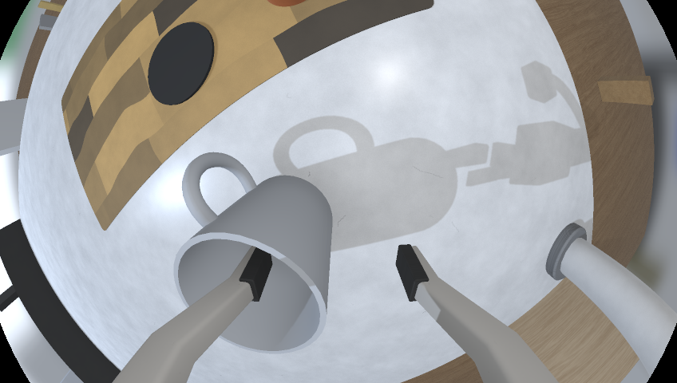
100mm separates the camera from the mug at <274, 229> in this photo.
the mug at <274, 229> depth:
100mm
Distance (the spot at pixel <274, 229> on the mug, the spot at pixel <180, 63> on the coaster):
198mm
